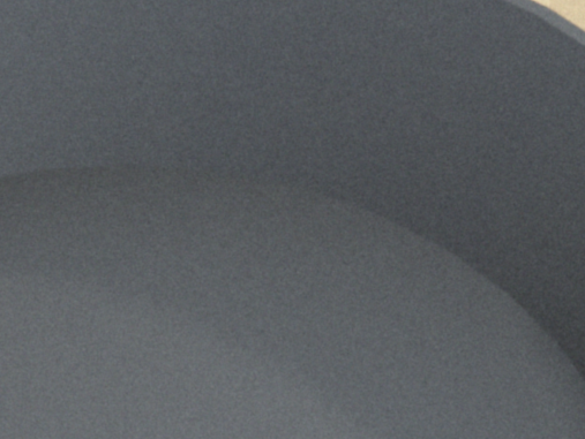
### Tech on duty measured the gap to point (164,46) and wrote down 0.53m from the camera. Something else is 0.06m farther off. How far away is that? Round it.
That would be 0.59m.

